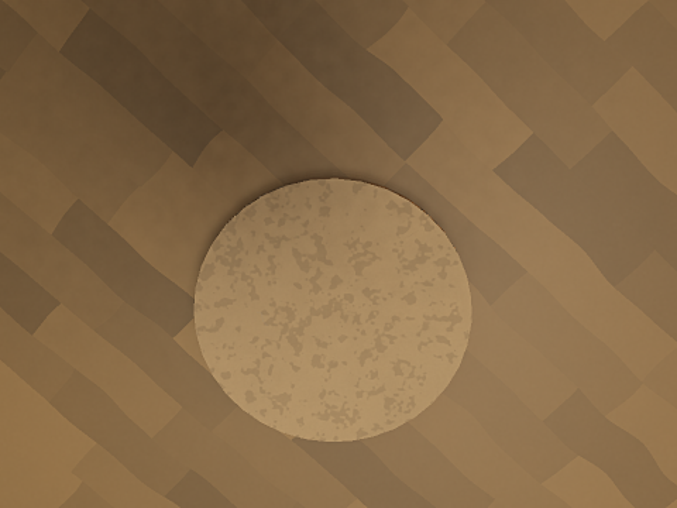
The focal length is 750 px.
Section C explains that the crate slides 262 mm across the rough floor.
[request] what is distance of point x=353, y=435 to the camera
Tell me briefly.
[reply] Depth: 254 mm.
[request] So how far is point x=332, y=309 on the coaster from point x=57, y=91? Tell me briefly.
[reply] My estimate is 110 mm.
